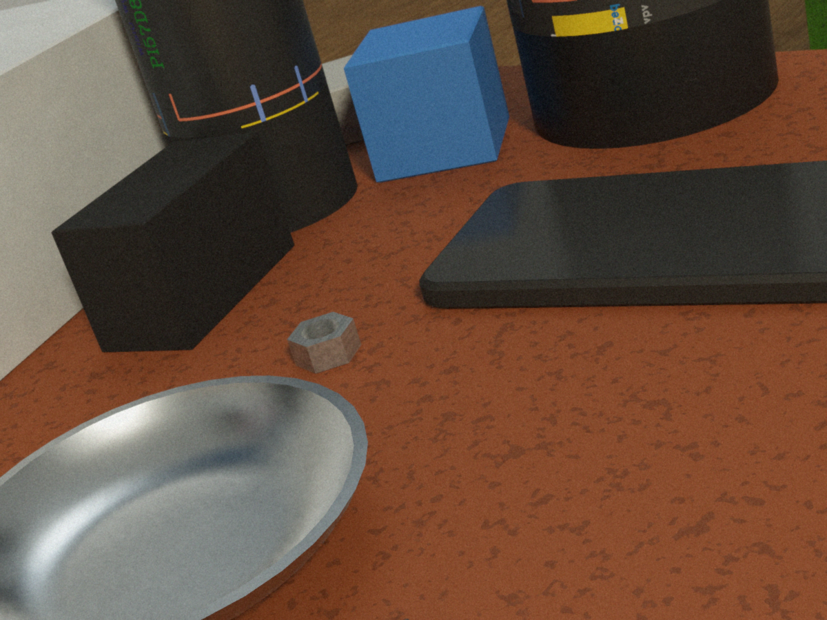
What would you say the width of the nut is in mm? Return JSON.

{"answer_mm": 18}

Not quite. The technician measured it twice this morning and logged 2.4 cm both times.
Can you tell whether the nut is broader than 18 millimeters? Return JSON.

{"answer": true}

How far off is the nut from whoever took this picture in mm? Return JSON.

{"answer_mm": 414}

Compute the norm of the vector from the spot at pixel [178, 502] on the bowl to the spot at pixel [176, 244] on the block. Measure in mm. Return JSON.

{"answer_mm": 129}

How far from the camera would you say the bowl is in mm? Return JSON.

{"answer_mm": 357}

